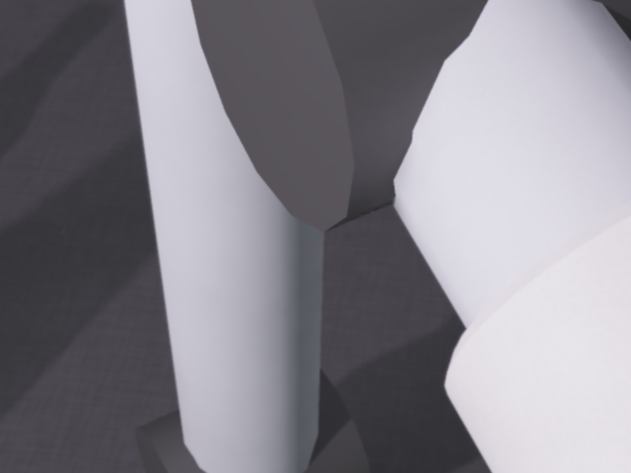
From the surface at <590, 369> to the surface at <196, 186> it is 181 millimeters.
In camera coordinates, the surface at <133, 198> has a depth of 807 millimeters.
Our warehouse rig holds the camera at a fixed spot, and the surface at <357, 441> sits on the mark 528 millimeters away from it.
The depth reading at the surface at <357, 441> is 528 millimeters.
